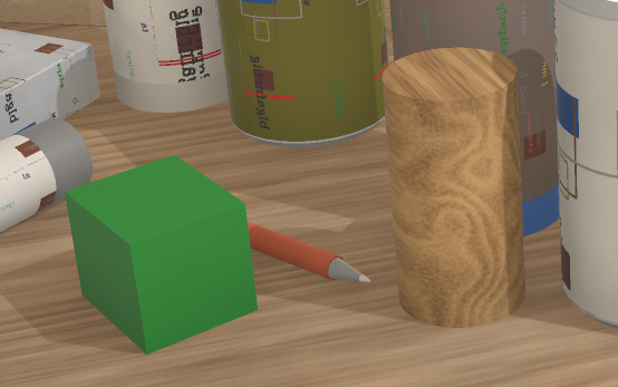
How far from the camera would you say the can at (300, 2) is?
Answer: About 67.9 cm.
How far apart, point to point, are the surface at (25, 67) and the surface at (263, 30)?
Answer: About 12.7 cm.
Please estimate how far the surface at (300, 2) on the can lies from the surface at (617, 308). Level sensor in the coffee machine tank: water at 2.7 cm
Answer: About 20.7 cm.
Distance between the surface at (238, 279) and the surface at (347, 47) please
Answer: About 15 cm.
